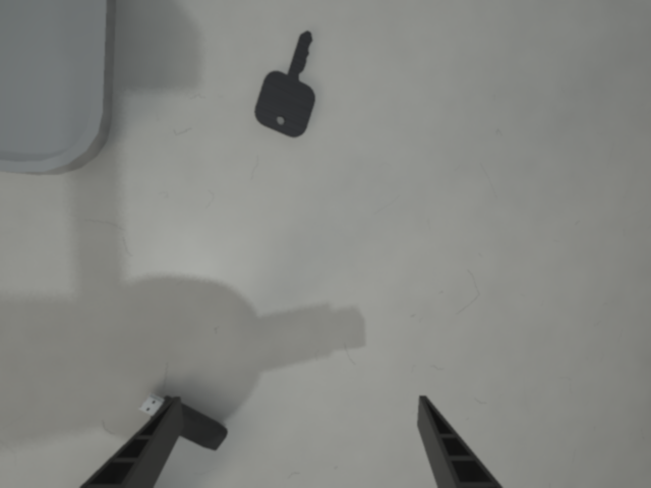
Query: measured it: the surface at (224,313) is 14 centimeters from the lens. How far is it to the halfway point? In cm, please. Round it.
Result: That would be 7 centimeters.
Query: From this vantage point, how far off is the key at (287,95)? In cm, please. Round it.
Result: That's 14 centimeters.
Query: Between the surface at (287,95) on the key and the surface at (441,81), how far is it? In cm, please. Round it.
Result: Straight line: 7 centimeters.
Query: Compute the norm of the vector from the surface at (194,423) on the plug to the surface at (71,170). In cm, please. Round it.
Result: Straight line: 10 centimeters.
